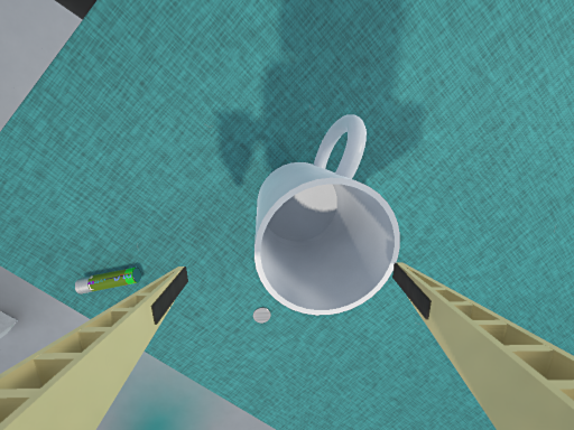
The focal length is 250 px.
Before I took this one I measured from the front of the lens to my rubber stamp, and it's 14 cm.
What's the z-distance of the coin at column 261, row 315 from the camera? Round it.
about 26 cm
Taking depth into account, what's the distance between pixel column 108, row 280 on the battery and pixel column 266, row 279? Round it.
about 17 cm
